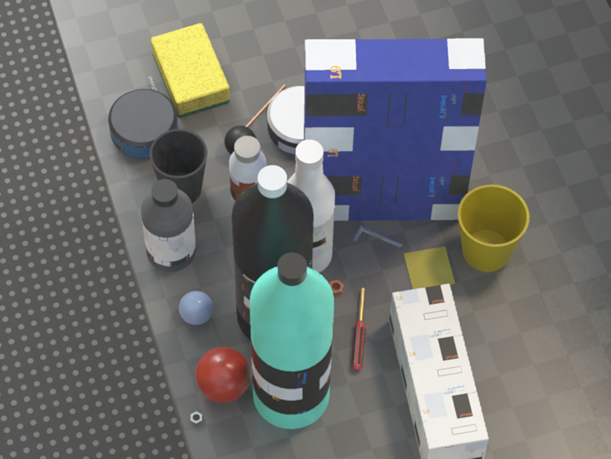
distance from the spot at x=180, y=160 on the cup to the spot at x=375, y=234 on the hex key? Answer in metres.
0.25m
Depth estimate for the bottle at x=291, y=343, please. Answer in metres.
1.89m
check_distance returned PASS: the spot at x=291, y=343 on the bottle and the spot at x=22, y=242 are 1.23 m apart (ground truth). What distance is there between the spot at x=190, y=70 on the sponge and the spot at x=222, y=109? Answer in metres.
0.06m
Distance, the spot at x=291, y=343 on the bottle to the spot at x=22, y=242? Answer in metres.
1.23m
